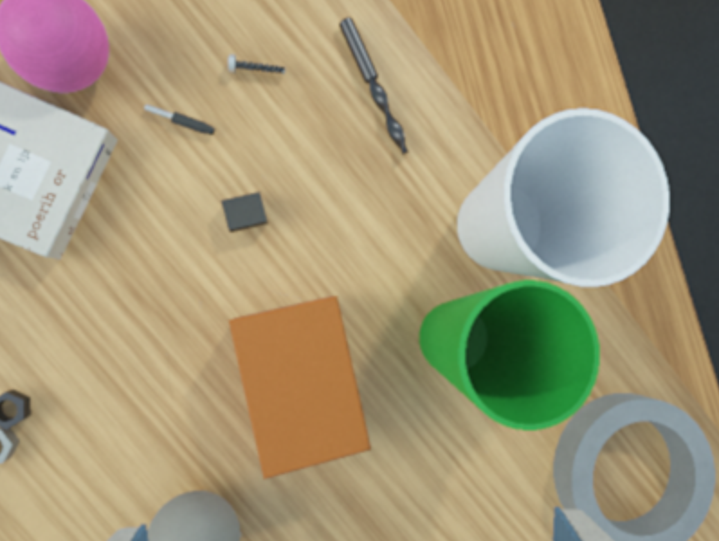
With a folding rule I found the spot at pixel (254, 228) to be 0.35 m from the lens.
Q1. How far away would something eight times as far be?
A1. It works out to 2.8 m.

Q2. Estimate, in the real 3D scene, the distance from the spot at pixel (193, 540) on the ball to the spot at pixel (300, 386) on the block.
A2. It comes to 0.099 m.

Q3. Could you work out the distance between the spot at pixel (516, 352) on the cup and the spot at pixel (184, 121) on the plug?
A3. It comes to 0.253 m.

